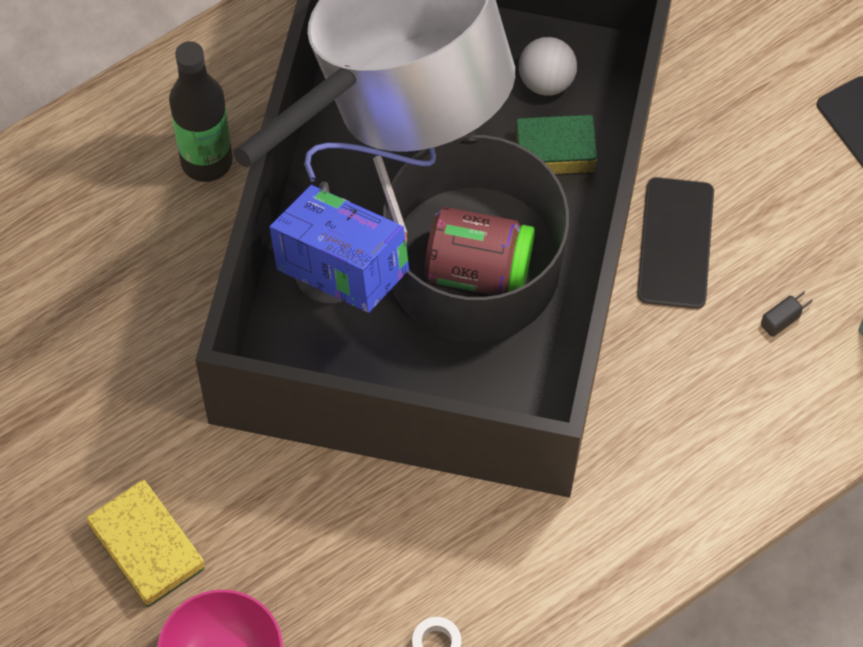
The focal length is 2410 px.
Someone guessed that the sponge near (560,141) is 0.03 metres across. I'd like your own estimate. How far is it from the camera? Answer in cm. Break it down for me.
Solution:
Real size ≈ 8.1 cm
Endpoints: (523, 146), (595, 143)
Size in the image = sqrt((595 - 523)^2 + (146 - 143)^2) = 72 px
Distance = focal length * real size / size in the image = 2410 * 8.1 / 72 = 271.1 cm
